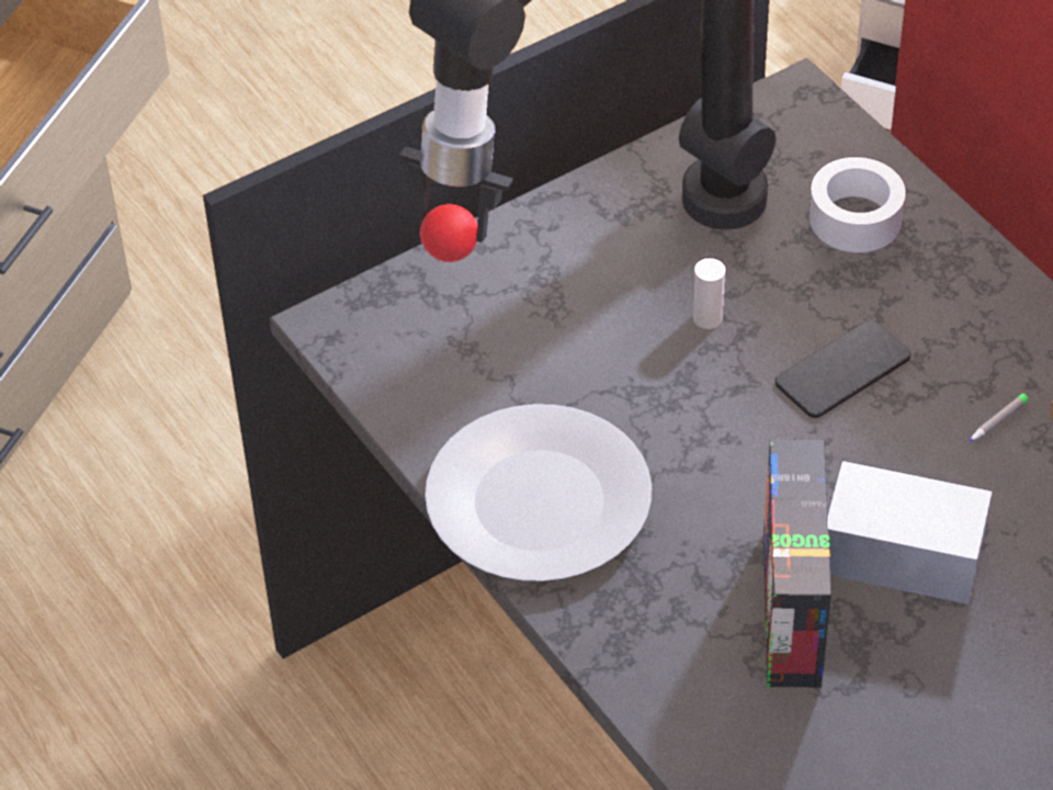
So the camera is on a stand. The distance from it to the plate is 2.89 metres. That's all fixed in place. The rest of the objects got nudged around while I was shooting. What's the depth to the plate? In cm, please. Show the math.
Distance = 289.0 cm (as stated)
Answer: 289.0 cm
